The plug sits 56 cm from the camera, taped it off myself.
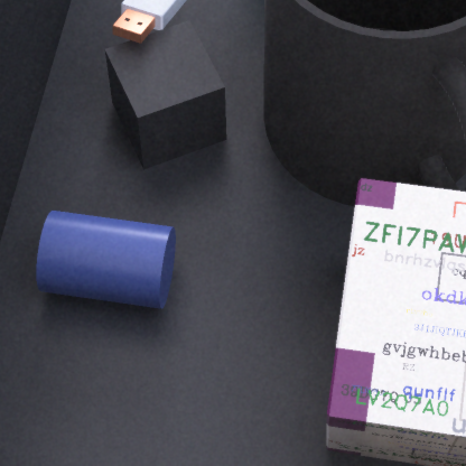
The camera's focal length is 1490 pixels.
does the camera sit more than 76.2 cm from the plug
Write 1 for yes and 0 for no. 0
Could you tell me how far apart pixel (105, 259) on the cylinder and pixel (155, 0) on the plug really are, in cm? 10.6
